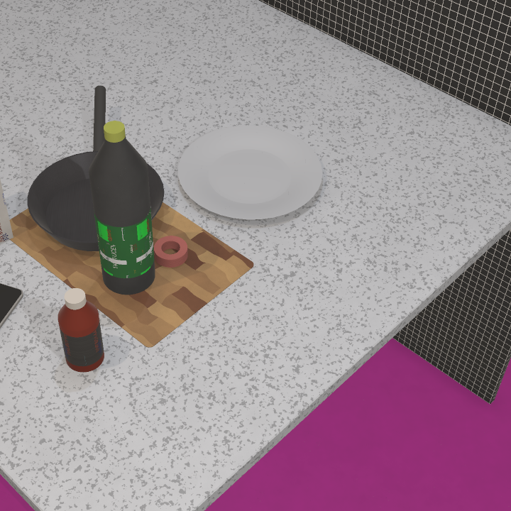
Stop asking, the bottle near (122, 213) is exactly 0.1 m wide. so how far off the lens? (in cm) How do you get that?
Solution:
True size = 10.0 cm, as given
Opposite edges: (93, 209), (150, 205)
Size in the image = √((150 - 93)² + (209 - 205)²) = 57 px
Focal length ≈ 900 px
Distance = focal length · true size / size in the image = 900 · 10.0 / 57 = 157.9 cm
